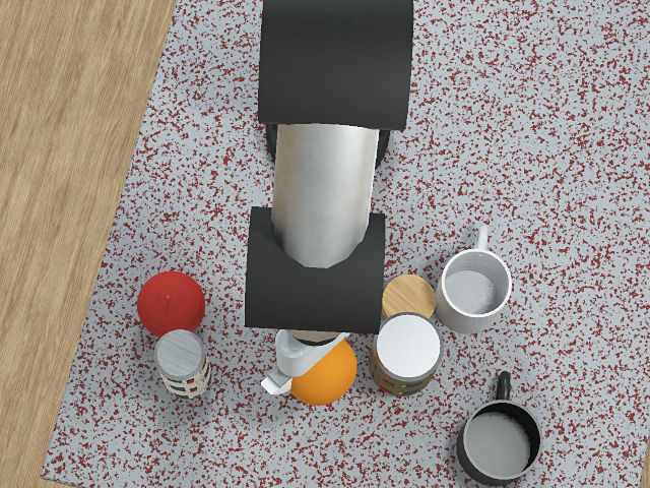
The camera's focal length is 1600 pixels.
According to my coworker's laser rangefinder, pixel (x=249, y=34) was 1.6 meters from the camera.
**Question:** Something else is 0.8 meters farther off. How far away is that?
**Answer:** 2.4 meters

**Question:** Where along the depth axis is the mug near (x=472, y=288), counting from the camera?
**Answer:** 1.54 meters

